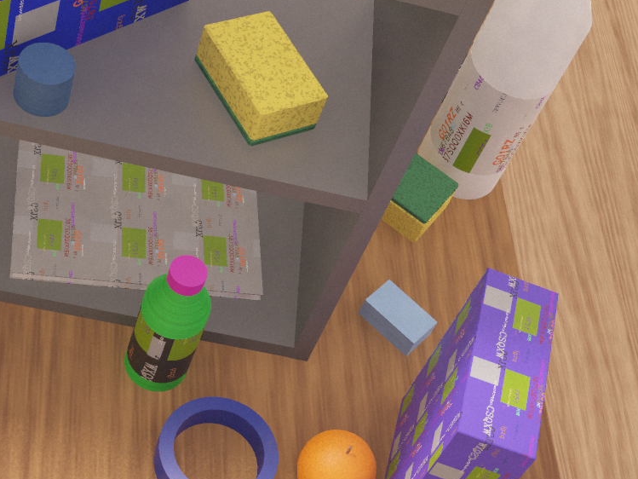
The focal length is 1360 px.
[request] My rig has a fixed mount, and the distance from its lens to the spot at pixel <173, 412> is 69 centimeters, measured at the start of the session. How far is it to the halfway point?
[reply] That comes to 34.5 centimeters.
